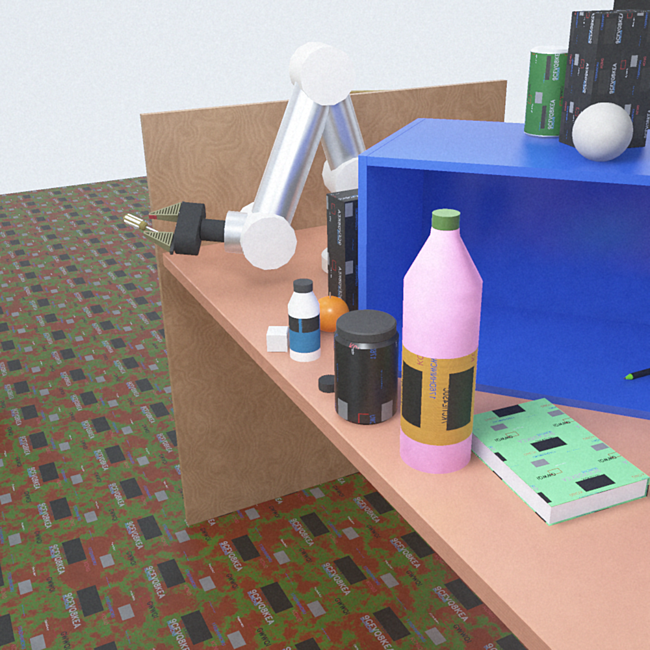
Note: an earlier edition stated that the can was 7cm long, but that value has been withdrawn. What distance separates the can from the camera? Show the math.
Real size ≈ 12.4 cm
Edges: (540, 137), (549, 45)
Apparent size = sqrt((549 - 540)^2 + (137 - 45)^2) = 92 px
Focal length ≈ 790 px
Distance from the camera = focal length * real size / apparent size = 790 * 12.4 / 92 = 106.5 cm
